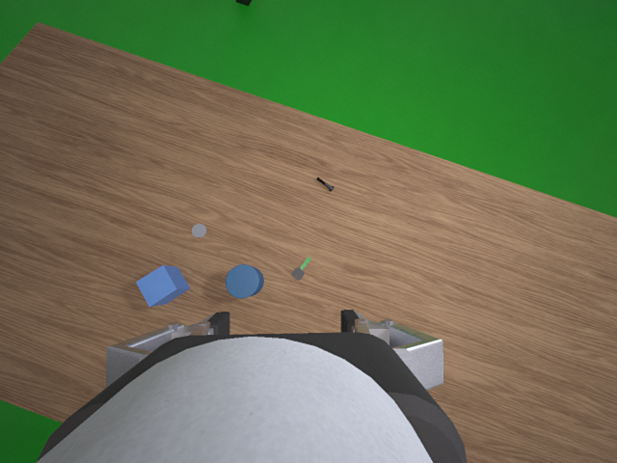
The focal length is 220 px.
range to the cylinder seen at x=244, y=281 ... 0.31m.
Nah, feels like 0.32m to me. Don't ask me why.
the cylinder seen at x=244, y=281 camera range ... 0.31m.
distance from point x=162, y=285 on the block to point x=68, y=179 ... 0.28m.
